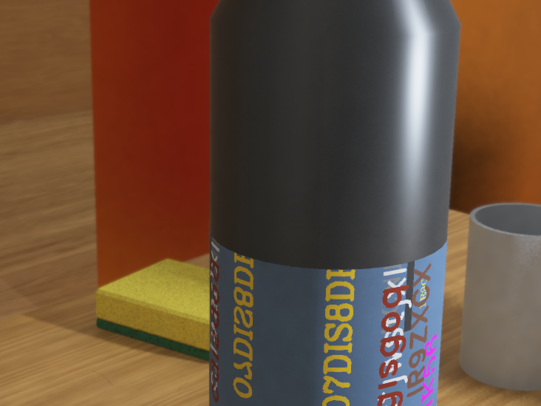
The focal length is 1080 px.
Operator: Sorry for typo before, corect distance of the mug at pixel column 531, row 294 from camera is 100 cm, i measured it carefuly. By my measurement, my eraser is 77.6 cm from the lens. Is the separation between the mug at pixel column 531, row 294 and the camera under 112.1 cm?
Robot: Yes.
